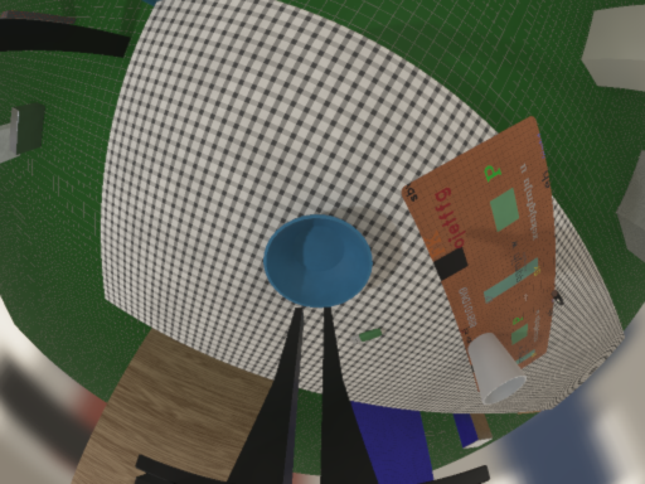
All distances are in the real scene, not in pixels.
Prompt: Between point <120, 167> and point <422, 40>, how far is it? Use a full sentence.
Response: A string stretched from point <422, 40> to point <120, 167> would measure 0.969 m.

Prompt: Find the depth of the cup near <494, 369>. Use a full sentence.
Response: Seen from the camera, the cup near <494, 369> lies at a depth of 0.289 m.

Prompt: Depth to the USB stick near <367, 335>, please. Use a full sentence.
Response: The USB stick near <367, 335> is at a depth of 0.339 m.

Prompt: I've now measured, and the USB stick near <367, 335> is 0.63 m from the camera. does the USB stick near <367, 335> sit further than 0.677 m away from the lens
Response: no

